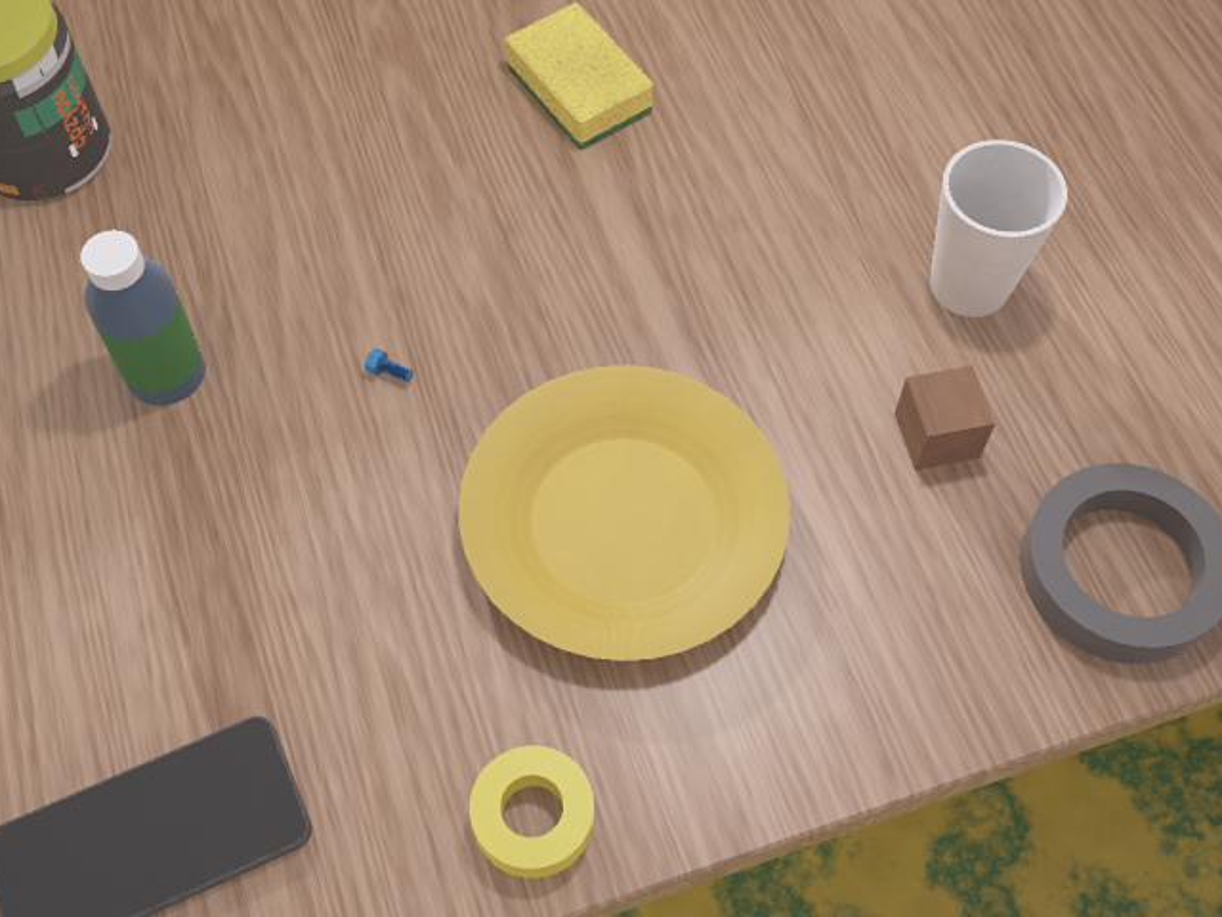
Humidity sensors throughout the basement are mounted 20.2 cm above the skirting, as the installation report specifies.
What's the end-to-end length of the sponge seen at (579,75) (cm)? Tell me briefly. Maybe 9.5 cm.
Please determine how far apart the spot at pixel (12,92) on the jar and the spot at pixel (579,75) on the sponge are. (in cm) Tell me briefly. Just about 34.7 cm.
